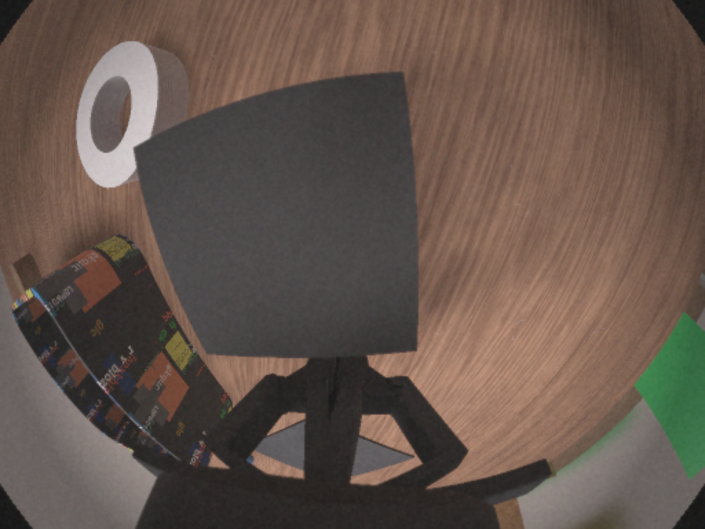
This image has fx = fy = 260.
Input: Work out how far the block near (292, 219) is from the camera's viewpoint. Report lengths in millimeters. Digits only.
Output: 40
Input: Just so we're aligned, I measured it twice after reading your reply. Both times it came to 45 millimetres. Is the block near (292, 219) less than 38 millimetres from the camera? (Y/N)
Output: N.
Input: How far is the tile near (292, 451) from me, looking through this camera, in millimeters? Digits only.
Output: 197
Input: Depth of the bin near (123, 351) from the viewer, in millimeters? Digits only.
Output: 88
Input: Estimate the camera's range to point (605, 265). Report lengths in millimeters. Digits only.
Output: 105
